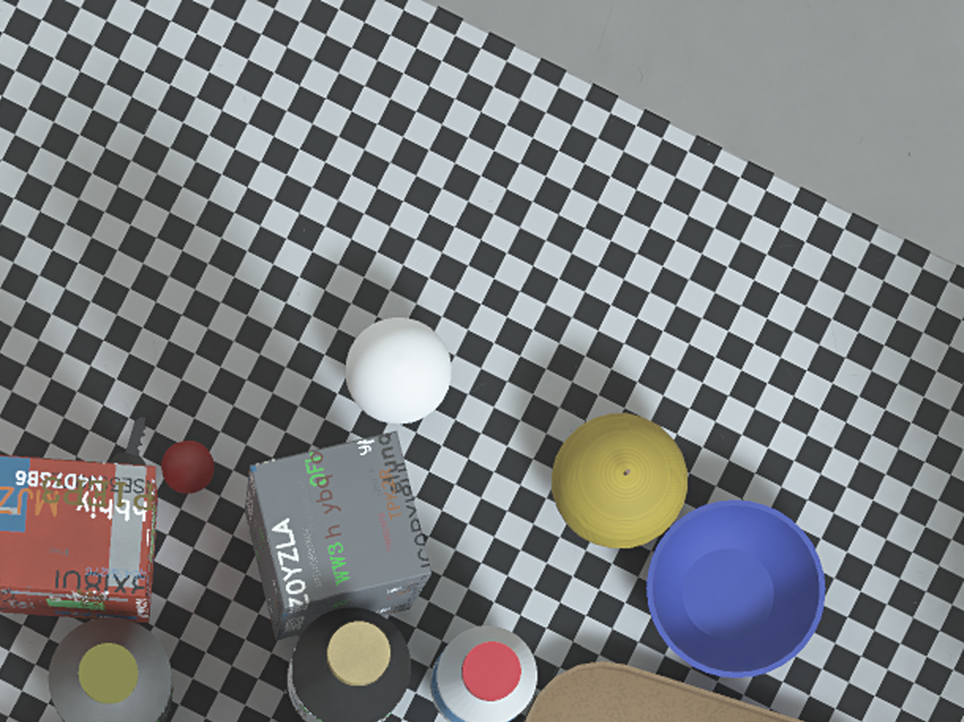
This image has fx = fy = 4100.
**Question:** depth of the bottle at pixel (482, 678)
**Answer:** Roughly 2.1 m.

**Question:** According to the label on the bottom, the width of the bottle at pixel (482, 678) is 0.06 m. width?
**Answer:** 0.06 m wide.

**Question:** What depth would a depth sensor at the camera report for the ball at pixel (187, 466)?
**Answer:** 2.18 m from the camera.

